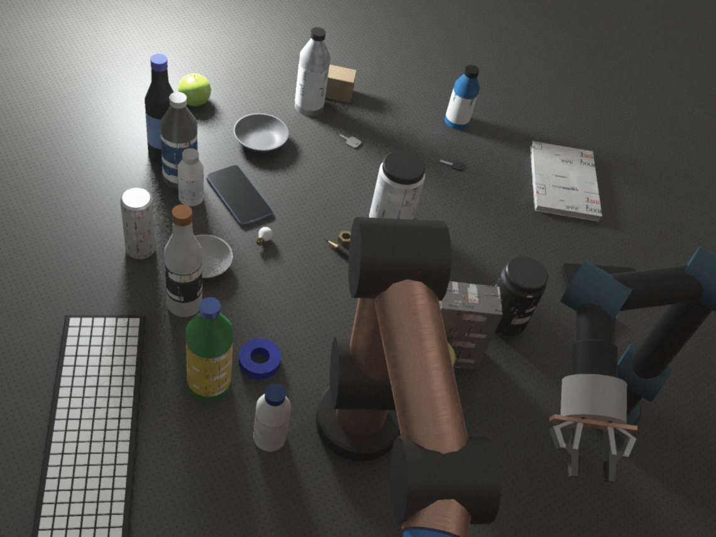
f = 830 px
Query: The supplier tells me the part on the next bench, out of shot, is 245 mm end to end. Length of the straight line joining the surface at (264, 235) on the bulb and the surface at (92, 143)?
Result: 420 mm
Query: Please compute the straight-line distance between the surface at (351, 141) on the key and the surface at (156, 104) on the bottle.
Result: 426 mm
